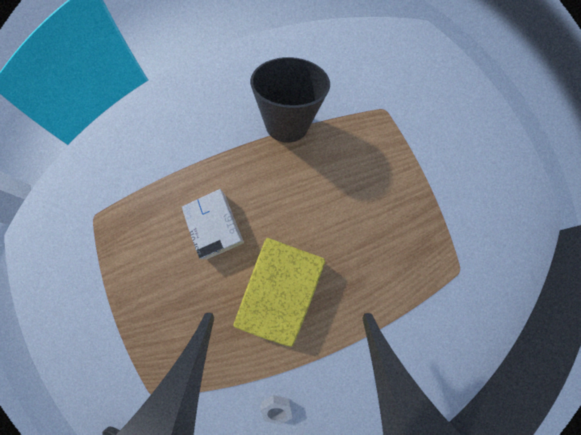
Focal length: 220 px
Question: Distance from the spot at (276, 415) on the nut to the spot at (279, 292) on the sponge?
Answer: approx. 192 mm

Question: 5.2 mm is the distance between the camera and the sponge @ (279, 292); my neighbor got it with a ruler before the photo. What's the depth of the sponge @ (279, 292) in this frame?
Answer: I think there's been a mix-up: it looks like 218 mm, not 5.2 mm.

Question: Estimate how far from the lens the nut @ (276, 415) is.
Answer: approx. 206 mm

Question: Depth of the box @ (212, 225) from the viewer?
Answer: approx. 236 mm

